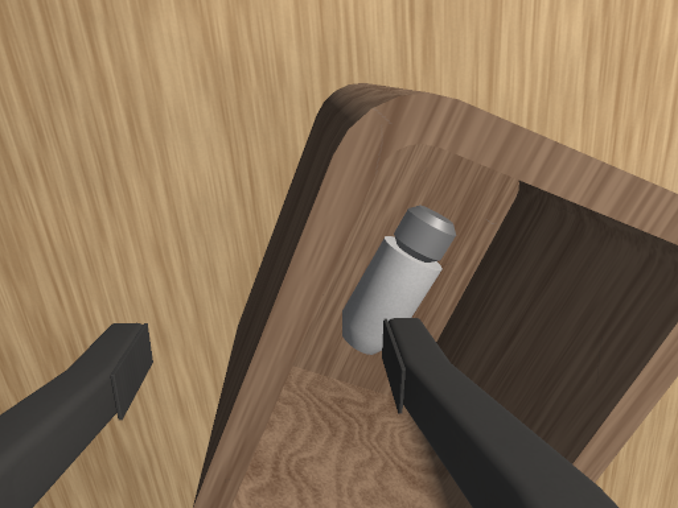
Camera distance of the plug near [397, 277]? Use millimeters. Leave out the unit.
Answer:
146
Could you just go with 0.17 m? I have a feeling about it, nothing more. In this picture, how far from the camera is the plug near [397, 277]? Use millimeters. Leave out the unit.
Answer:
146
